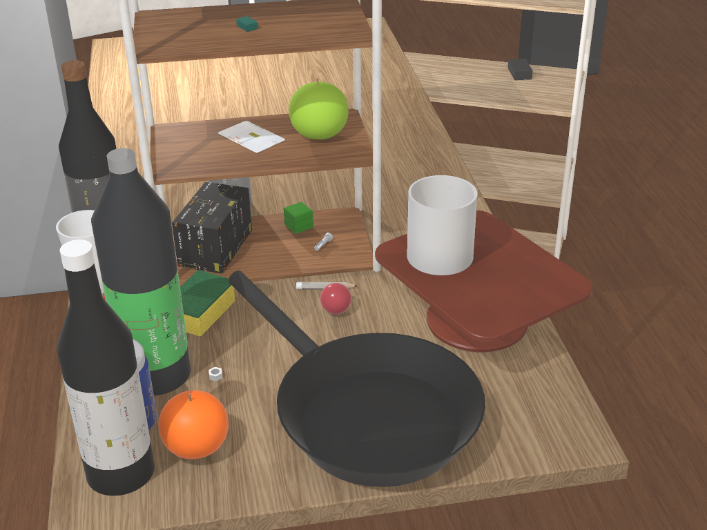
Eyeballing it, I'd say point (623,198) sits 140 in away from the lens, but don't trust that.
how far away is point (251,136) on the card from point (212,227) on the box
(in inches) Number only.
5.5
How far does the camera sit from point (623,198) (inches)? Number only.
124
